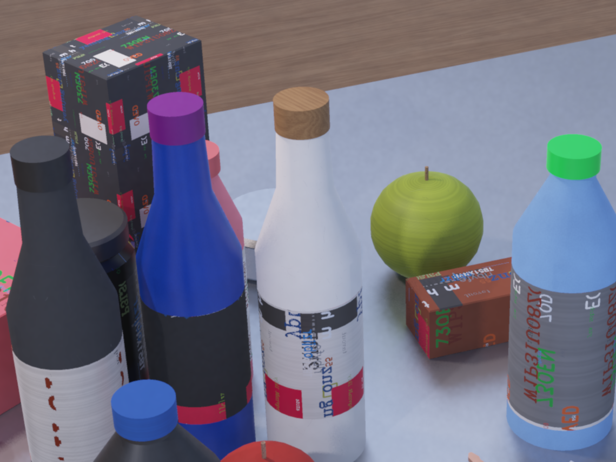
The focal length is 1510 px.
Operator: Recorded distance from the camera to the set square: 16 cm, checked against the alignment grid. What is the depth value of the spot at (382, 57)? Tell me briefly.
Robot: Looks like 322.9 cm.
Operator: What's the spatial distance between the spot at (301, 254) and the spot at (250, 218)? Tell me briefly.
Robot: approx 26.9 cm
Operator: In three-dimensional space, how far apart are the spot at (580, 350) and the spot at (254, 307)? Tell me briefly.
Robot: Estimated: 26.8 cm.
